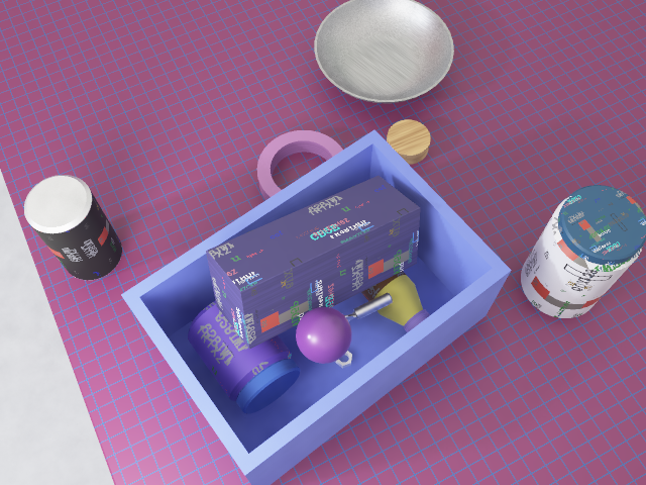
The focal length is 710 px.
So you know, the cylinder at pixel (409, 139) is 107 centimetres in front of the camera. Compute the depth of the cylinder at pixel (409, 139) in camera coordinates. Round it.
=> 107 centimetres
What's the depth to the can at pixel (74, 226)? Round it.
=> approx. 87 centimetres
